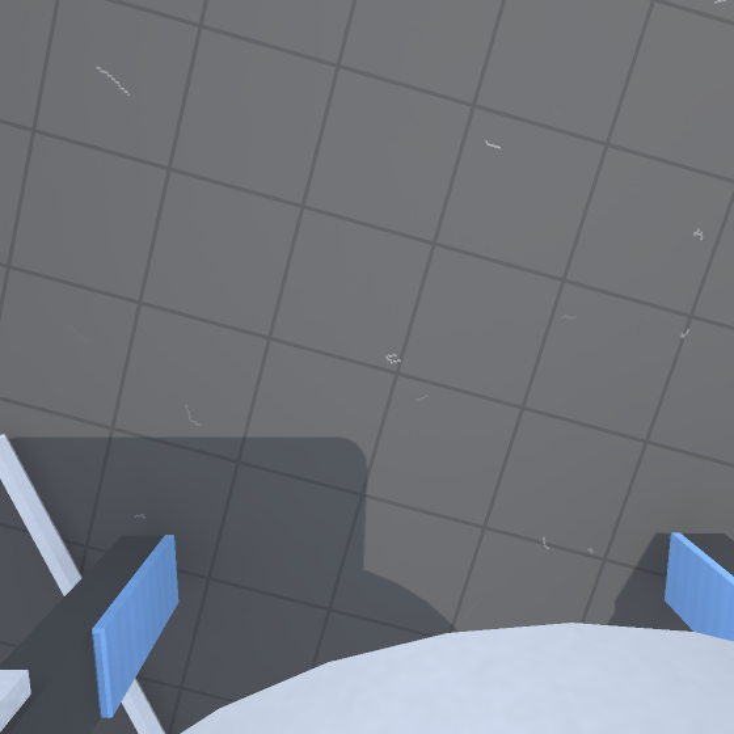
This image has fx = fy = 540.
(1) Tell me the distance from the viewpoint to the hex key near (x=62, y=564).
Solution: 96 mm.
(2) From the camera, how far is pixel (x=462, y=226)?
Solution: 92 mm.
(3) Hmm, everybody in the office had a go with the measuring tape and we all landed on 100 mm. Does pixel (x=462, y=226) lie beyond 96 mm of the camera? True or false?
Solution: True.
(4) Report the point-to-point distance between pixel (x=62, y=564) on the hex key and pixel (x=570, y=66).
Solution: 134 mm.
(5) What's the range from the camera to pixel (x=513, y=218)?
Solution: 100 mm.
